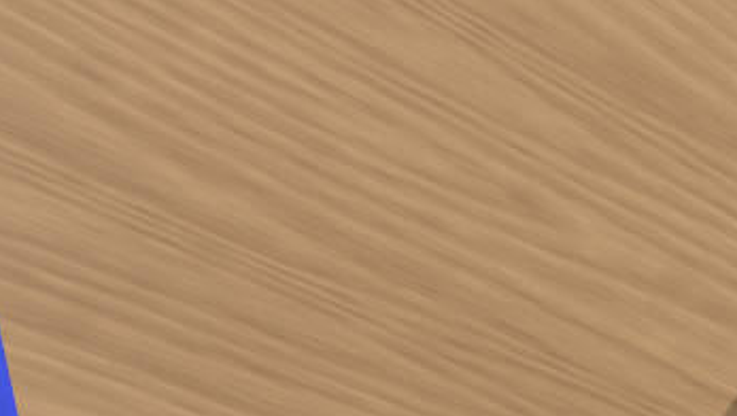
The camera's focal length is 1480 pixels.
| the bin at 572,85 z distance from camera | 219mm. |
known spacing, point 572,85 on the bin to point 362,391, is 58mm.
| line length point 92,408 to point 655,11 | 101mm. |
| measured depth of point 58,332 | 214mm. |
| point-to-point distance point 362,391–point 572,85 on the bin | 58mm. |
